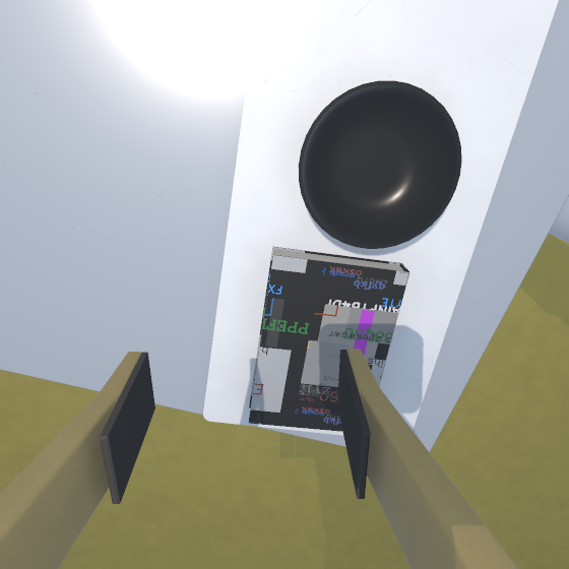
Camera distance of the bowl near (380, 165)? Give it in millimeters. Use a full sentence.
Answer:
In camera coordinates, the bowl near (380, 165) has a depth of 388 mm.
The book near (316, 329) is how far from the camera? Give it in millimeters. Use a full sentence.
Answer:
Seen from the camera, the book near (316, 329) lies at a depth of 421 mm.
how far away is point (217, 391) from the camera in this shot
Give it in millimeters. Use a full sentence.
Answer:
Seen from the camera, point (217, 391) lies at a depth of 469 mm.
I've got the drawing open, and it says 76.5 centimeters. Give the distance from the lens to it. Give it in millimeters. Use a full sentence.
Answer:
The camera depth at point (217, 391) is 765 mm.
